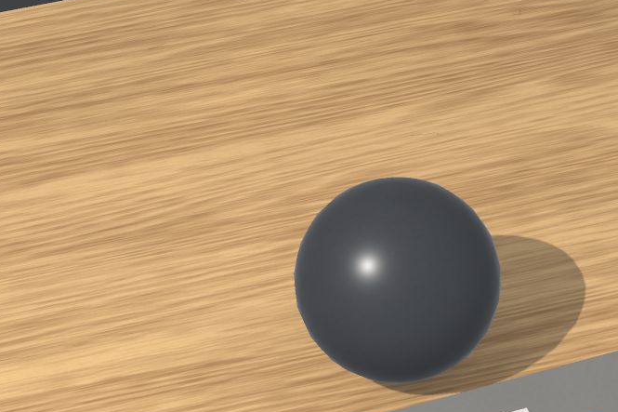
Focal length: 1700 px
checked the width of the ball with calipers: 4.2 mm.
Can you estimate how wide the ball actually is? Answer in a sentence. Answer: About 4.2 cm, going by the photo. Is 4.2 mm a typo?
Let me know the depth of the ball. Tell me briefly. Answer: 33.3 cm from the camera.
